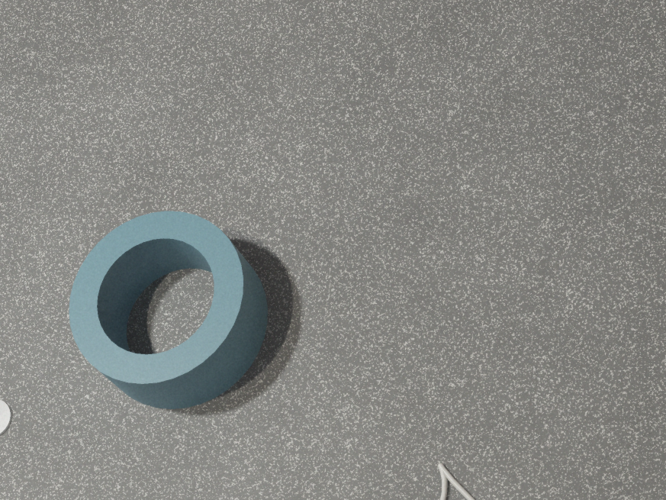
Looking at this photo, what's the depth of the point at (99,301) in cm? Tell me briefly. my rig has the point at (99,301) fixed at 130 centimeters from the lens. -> 130 centimeters, as you mentioned.
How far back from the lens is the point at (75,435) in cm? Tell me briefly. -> 132.3 centimeters.
